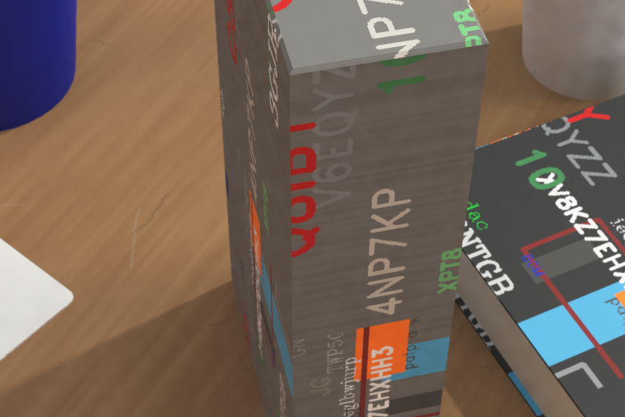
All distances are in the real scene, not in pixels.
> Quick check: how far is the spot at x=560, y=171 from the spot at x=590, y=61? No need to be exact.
about 6cm
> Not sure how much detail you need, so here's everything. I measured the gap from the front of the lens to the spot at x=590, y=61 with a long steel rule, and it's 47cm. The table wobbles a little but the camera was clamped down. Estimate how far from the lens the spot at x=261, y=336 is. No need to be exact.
about 37cm
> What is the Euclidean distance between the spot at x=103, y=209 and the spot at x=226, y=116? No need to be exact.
about 10cm
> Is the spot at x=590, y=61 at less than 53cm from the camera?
yes
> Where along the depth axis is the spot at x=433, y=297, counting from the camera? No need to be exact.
about 31cm
